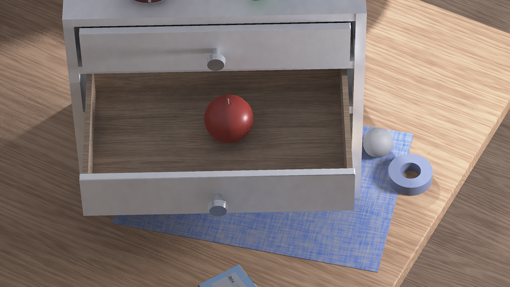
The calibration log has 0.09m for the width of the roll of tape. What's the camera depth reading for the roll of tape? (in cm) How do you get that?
Real span = 9.0 cm (given)
Endpoints: (388, 174), (432, 174)
Span in pixels = 432 - 388 = 44 px
Focal length ≈ 2200 px
Depth = focal length * real span / span in pixels = 2200 * 9.0 / 44 = 450.0 cm
